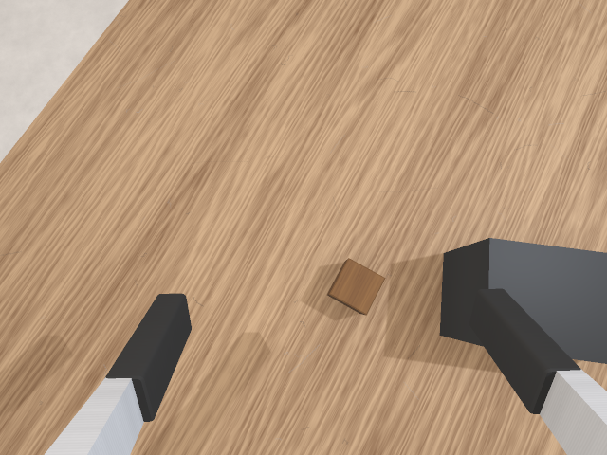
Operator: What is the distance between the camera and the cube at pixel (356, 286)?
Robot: 197 millimetres.
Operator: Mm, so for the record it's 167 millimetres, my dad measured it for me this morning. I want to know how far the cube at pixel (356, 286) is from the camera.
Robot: 167 millimetres.
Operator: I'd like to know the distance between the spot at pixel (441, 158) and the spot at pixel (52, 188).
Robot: 229 millimetres.
